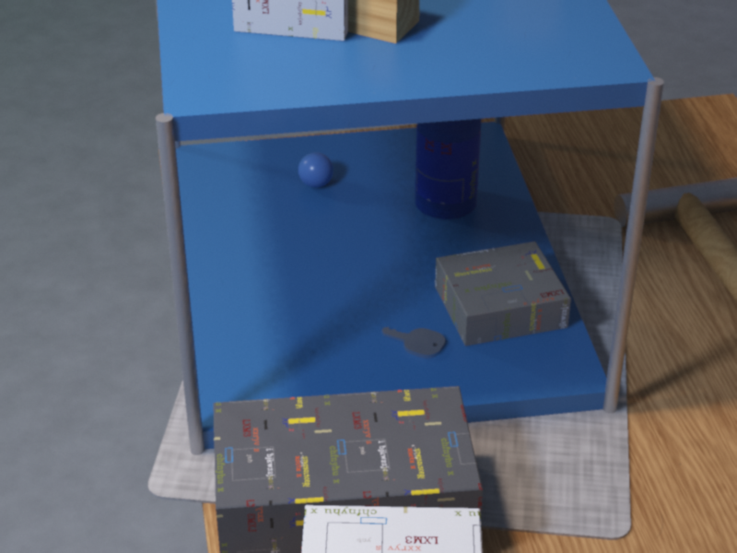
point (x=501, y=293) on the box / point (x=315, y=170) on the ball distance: 0.22 meters
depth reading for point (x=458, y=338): 1.04 meters
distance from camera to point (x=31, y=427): 2.21 meters
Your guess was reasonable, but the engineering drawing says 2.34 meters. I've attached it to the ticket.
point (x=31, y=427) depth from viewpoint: 2.34 meters
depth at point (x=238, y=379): 1.07 meters
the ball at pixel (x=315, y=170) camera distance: 1.25 meters
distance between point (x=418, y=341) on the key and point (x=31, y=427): 1.39 meters
